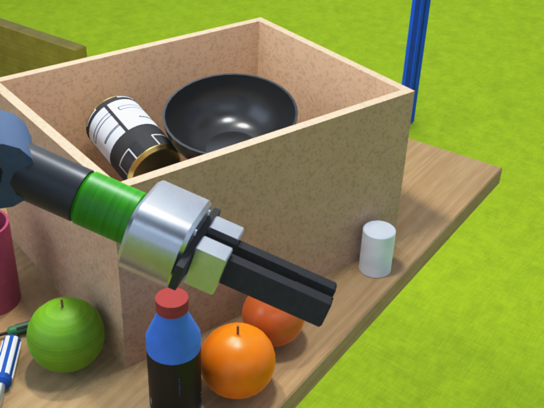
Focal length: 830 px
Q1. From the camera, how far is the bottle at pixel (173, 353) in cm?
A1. 75.4 cm.

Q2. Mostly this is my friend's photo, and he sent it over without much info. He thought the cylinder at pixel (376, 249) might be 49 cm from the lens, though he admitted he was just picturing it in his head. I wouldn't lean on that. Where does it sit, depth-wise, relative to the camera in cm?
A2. 100.4 cm.

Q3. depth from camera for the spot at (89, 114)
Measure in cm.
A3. 105.3 cm.

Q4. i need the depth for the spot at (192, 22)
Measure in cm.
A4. 391.6 cm.

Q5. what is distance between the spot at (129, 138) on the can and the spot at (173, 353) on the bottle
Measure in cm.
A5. 31.7 cm.

